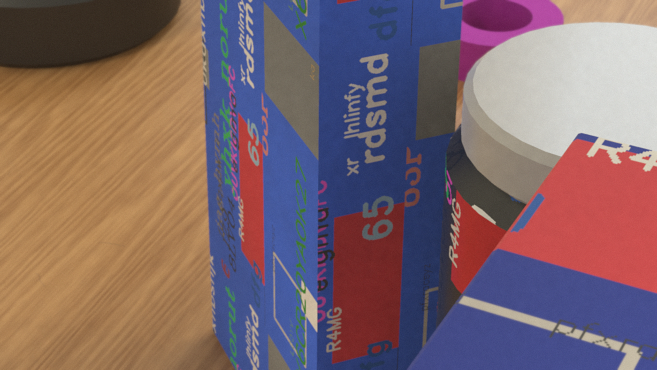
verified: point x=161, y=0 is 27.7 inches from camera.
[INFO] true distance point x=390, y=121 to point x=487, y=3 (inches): 12.5
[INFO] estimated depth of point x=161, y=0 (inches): 27.7
